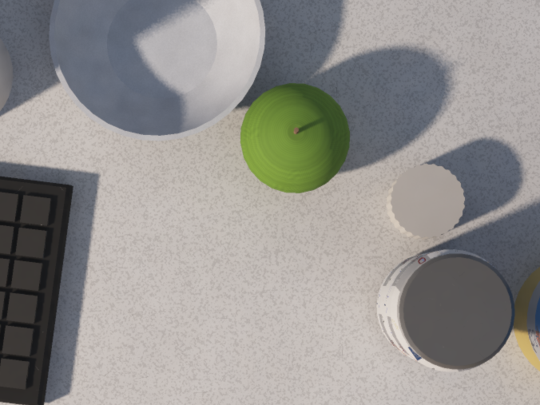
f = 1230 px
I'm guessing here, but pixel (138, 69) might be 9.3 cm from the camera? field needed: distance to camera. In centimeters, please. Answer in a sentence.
That's 72.9 cm.
